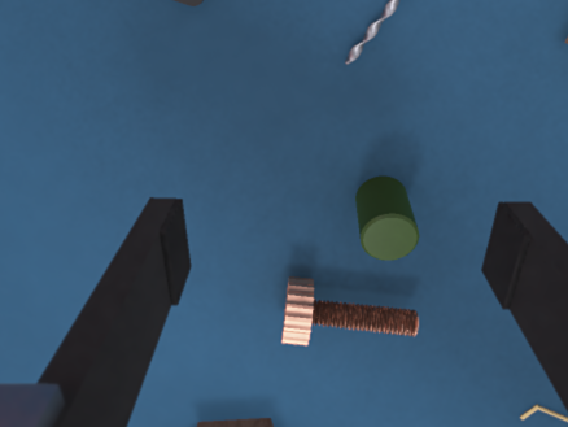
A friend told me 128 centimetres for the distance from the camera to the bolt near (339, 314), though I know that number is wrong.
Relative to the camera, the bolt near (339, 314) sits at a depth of 26 centimetres.
